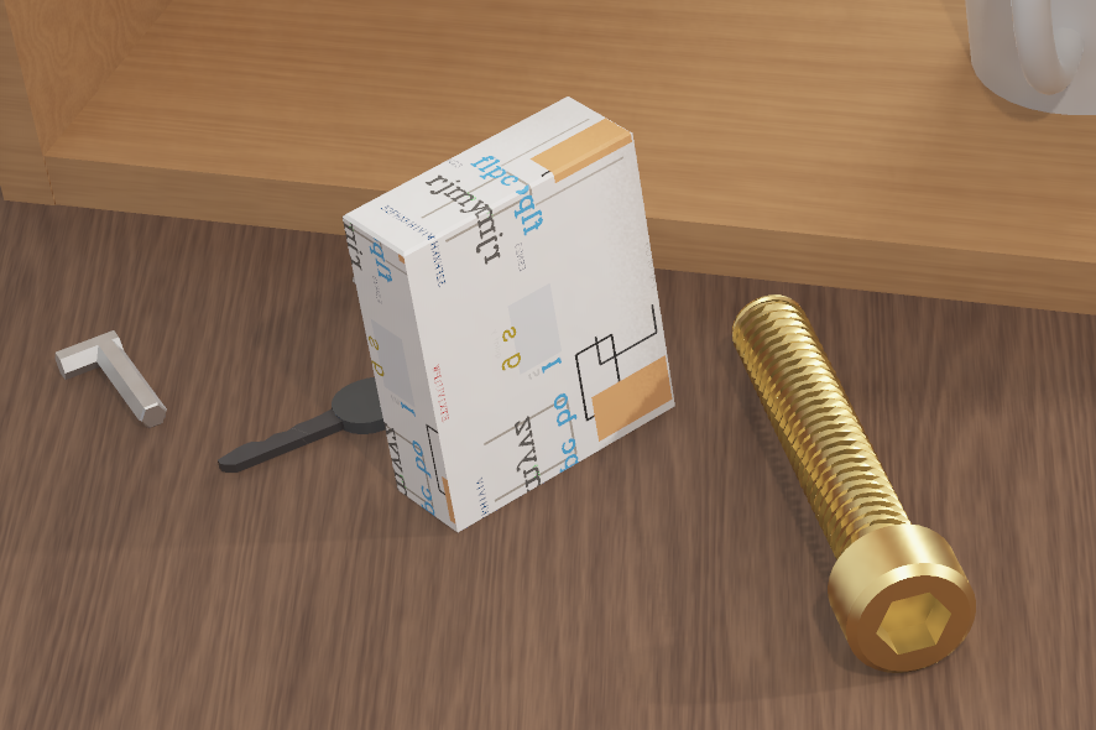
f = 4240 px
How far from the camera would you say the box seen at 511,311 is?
1024 mm
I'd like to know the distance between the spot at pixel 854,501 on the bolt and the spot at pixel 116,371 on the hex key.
221 mm
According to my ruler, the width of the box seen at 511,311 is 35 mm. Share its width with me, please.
35 mm
